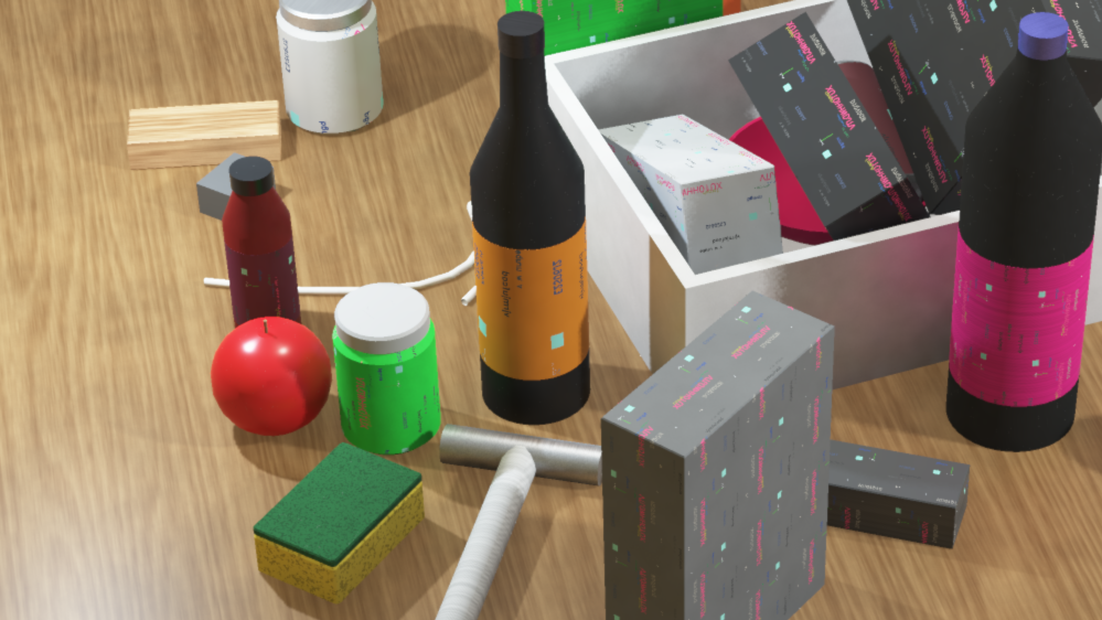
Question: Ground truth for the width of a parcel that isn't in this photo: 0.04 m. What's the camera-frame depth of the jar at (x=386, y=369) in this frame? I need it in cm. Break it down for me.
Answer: True span ≈ 11.6 cm
Opposite edges: (378, 284), (395, 454)
Span in pixels = √((395 − 378)² + (454 − 284)²) = 171 px
Focal length ≈ 3050 px
Distance = focal length × true span ÷ span in pixels = 3050 × 11.6 ÷ 171 = 206.9 cm
